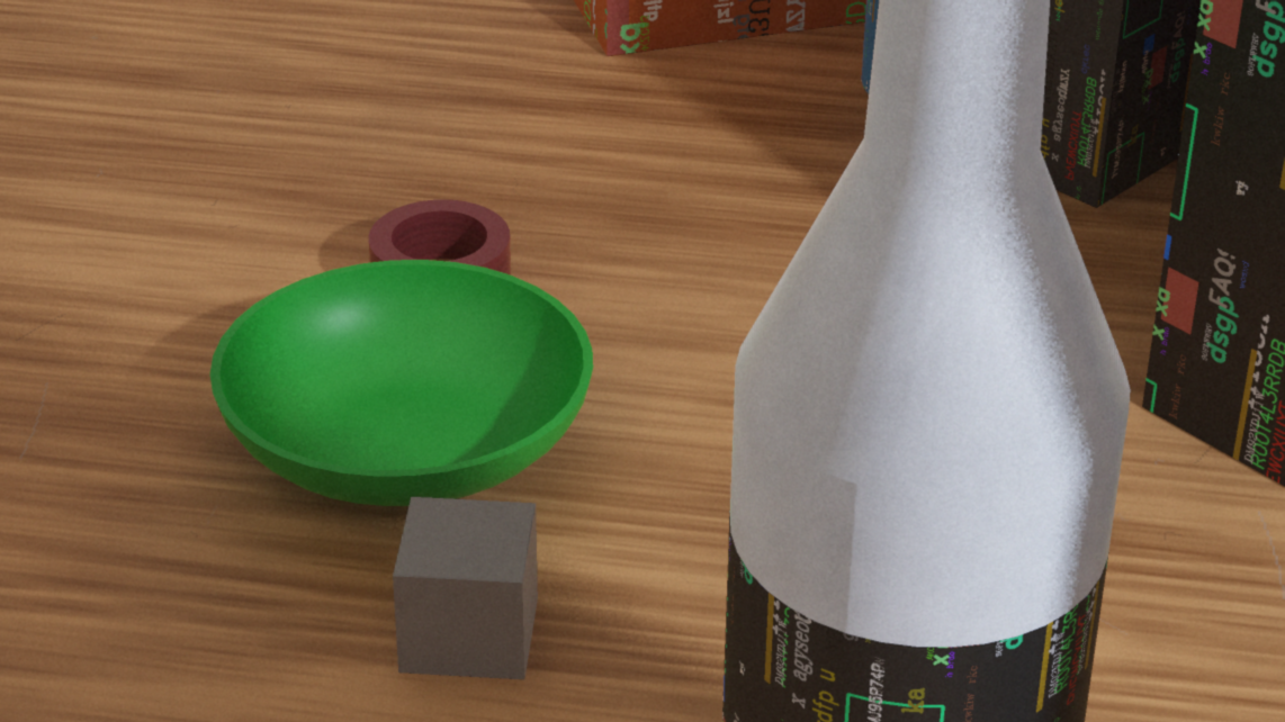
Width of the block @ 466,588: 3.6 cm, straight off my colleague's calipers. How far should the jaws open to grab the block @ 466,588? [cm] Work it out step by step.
Real size ≈ 3.6 cm (as stated)
So the width is 3.6 cm.
